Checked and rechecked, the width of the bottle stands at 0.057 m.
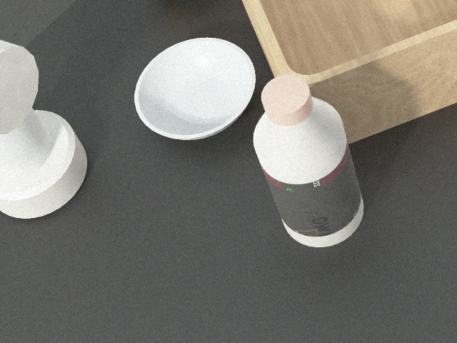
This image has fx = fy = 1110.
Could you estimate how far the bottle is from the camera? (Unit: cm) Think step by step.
True size ≈ 5.7 cm (given)
Opposite edges: (264, 172), (348, 148)
Size in pixels = sqrt((348 - 264)^2 + (172 - 148)^2) = 87 px
Distance from the camera = focal length * true size / size in pixels = 1110 * 5.7 / 87 = 72.7 cm
